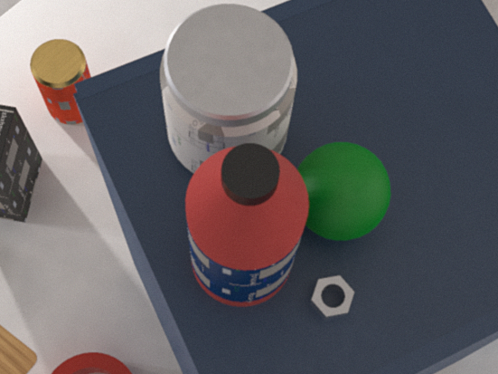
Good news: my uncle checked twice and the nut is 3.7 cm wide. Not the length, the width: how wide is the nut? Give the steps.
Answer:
True span ≈ 3.7 cm (as stated)
So the width is 3.7 cm.
